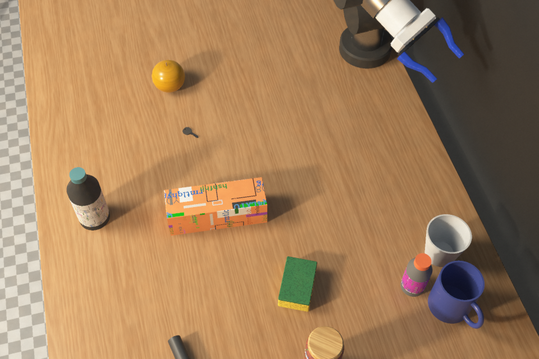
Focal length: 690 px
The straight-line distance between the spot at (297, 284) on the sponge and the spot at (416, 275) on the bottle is 0.7 feet.
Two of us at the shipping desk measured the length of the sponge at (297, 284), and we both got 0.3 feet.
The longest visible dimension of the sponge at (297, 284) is 0.3 feet.
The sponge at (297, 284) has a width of 0.2 feet.
